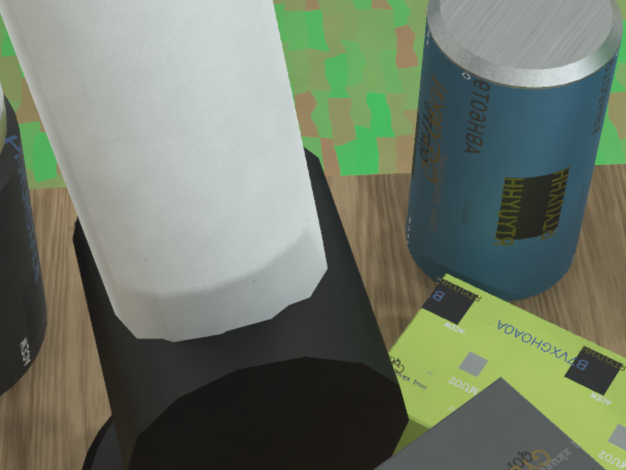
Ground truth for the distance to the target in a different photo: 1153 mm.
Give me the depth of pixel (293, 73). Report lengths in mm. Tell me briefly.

The camera sees pixel (293, 73) at a depth of 2092 mm.

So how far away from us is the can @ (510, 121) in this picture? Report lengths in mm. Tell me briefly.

Along the camera's viewing axis, the can @ (510, 121) is 591 mm out.

